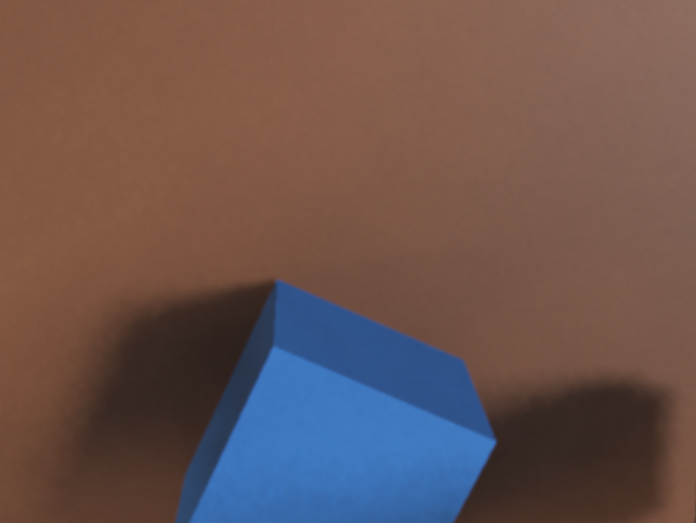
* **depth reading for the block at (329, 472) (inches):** 4.5
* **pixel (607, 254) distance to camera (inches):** 5.3
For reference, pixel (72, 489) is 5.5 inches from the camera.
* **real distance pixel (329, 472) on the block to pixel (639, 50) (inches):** 2.4
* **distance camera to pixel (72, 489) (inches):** 5.5
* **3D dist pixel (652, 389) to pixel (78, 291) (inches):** 2.8
